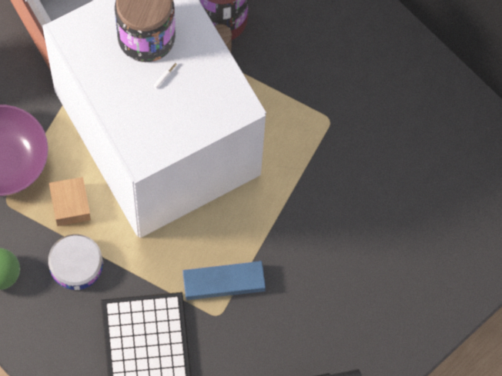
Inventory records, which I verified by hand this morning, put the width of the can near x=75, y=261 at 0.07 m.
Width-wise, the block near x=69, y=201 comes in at 0.04 m.
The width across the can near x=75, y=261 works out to 0.07 m.
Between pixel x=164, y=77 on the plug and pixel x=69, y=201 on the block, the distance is 0.27 m.
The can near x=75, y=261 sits 2.77 m from the camera.
